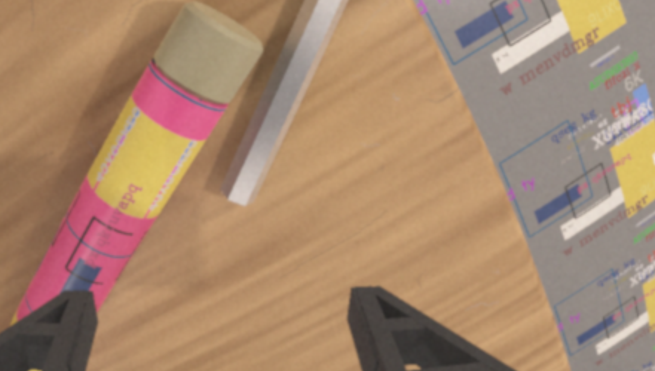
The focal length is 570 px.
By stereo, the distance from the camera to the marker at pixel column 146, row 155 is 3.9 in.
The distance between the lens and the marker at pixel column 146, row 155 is 3.9 in.
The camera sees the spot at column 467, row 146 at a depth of 5 in.
